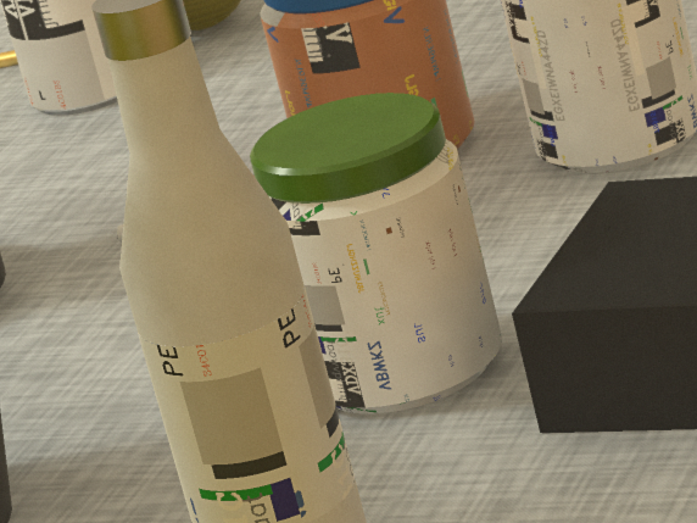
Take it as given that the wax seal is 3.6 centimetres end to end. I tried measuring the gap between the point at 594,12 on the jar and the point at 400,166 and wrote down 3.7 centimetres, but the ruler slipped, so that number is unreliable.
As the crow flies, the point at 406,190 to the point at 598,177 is 23 centimetres.
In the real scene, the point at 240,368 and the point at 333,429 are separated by 4.9 centimetres, point to point.
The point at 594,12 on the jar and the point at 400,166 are 21.3 centimetres apart.
